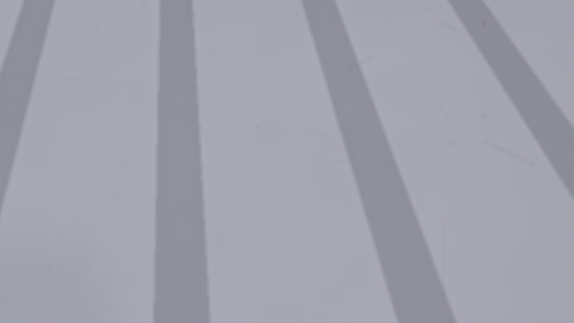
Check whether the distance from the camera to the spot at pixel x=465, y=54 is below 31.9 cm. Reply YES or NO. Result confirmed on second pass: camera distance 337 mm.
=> NO
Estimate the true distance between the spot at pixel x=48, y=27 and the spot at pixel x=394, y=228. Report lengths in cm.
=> 20.6 cm
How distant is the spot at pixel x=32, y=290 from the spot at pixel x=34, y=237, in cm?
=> 2.5 cm
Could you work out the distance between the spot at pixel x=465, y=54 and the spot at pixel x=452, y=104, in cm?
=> 3.9 cm
